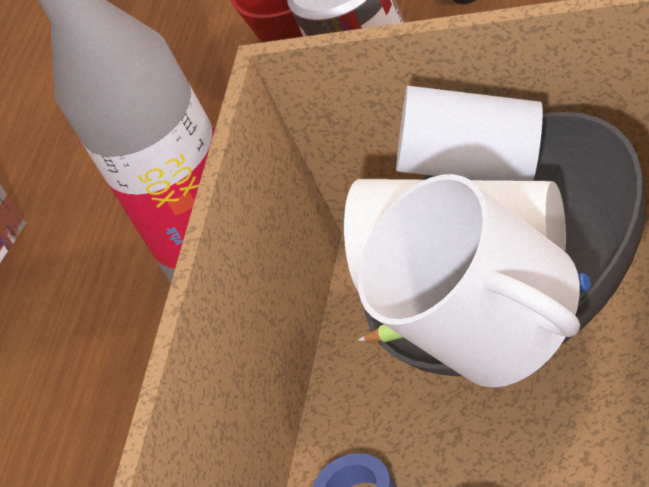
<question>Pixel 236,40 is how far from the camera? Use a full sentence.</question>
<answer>The depth of pixel 236,40 is 142.4 centimetres.</answer>
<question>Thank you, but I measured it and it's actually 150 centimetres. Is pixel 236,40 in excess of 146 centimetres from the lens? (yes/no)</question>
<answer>yes</answer>
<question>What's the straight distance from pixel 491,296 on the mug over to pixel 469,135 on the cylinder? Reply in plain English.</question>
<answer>Straight-line distance, pixel 491,296 on the mug to pixel 469,135 on the cylinder: 16.8 centimetres.</answer>
